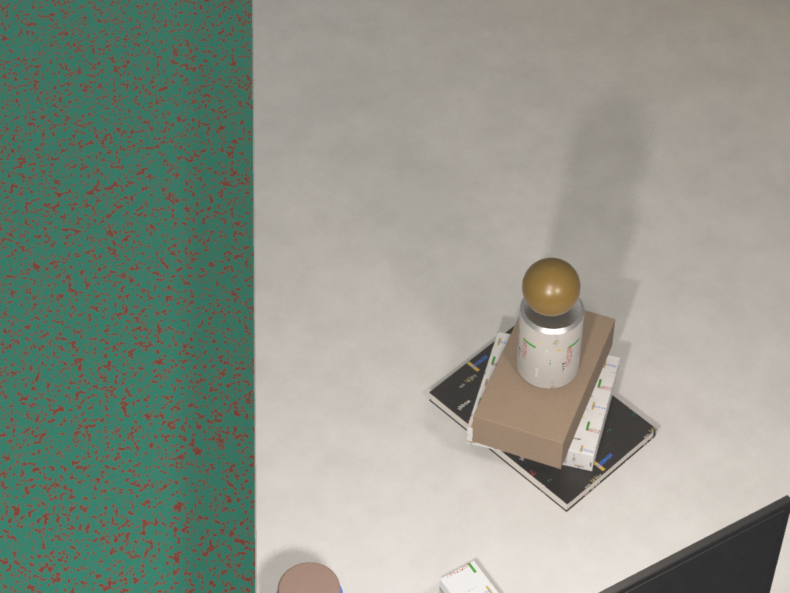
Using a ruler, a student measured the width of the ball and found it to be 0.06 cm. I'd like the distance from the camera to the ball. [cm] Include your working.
0.06 cm can't be right, so I'll go by the picture.
Real span ≈ 6.4 cm
Edges: (523, 283), (579, 289)
Apparent span = √((579 - 523)² + (289 - 283)²) = 56 px
Focal length ≈ 2030 px
Distance from the camera = focal length · real span / apparent span = 2030 · 6.4 / 56 = 232.0 cm
